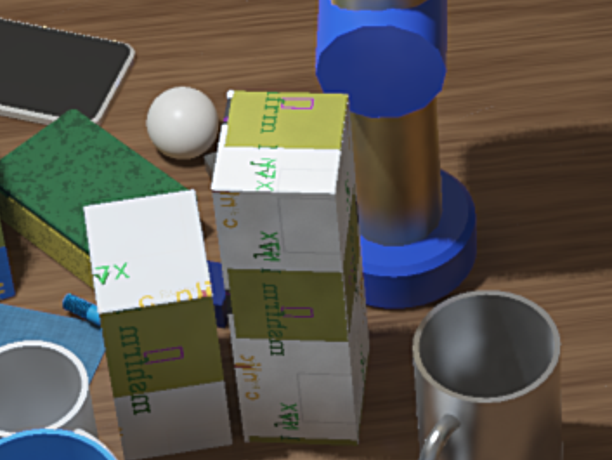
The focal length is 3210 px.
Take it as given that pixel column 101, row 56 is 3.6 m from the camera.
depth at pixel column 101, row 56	3.6 m
